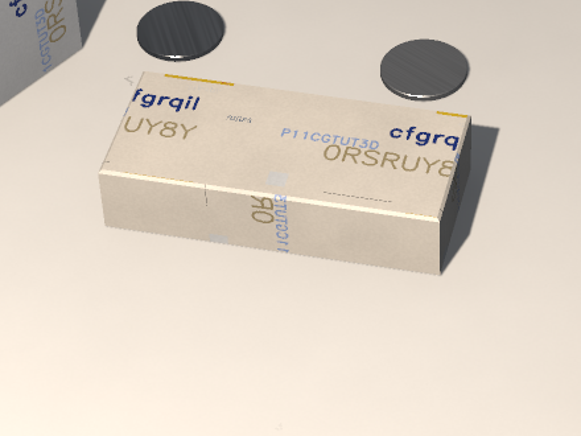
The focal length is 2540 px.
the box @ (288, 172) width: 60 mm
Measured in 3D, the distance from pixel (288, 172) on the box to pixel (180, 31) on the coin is 119 mm.
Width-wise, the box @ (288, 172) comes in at 60 mm.
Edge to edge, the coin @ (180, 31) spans 34 mm.
